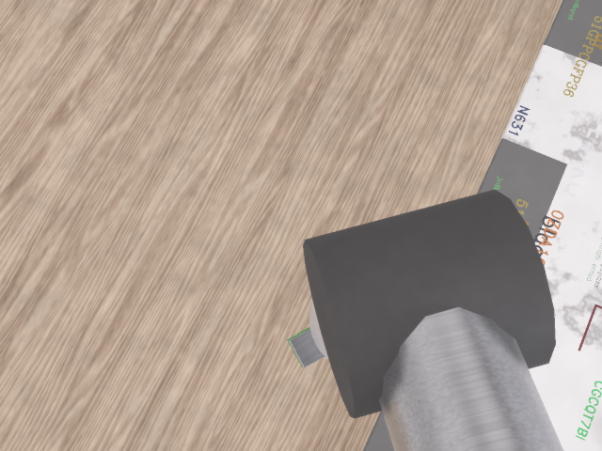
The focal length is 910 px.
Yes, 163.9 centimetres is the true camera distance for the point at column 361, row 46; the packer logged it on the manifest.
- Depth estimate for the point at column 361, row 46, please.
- 163.9 centimetres.
